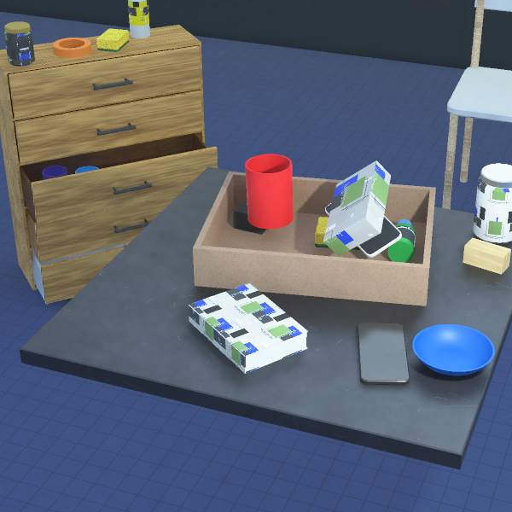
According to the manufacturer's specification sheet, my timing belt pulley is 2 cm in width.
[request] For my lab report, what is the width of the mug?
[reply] I'd say 8 cm.
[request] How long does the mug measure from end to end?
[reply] It's about 14 cm long.
